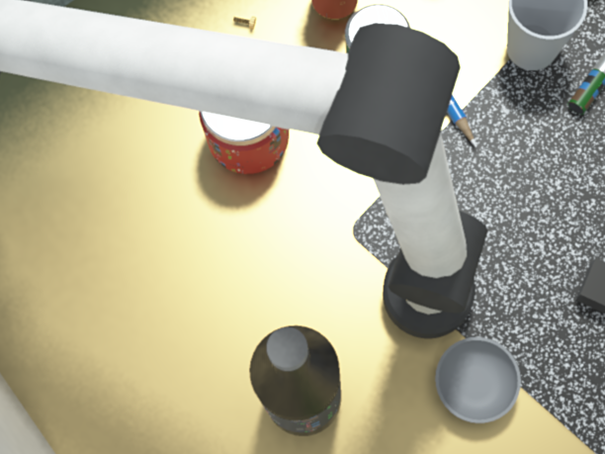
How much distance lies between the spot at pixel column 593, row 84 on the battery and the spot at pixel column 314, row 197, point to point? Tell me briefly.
About 32.1 cm.
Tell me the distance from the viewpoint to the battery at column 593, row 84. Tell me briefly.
116.3 cm.
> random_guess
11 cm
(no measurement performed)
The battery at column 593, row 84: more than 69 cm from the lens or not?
Yes
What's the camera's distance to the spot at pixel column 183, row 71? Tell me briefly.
I'd say 72.2 cm.
